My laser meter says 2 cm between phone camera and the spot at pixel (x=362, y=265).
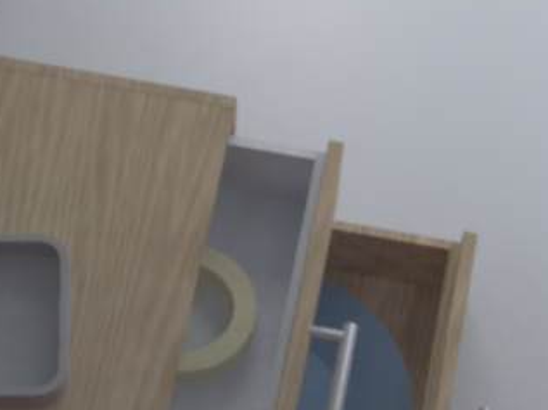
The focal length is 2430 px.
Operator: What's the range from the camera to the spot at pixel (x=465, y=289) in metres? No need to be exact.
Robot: 1.9 m
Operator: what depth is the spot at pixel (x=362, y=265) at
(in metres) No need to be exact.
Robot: That 2 cm doesn't fit this picture. I'd estimate 2 m.
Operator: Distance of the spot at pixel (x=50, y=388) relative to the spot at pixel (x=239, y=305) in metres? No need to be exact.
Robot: 0.2 m
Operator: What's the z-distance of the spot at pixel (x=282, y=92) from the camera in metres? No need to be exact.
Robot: 2.1 m
